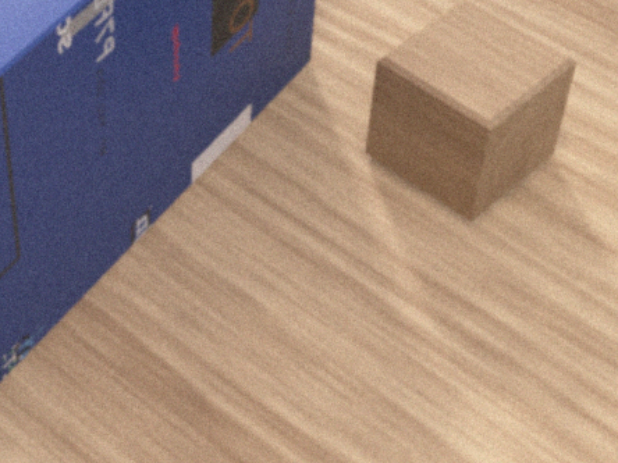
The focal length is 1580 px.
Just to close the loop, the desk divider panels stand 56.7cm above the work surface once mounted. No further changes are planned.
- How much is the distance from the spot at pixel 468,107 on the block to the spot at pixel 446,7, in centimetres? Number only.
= 9
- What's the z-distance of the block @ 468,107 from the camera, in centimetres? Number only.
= 39.4
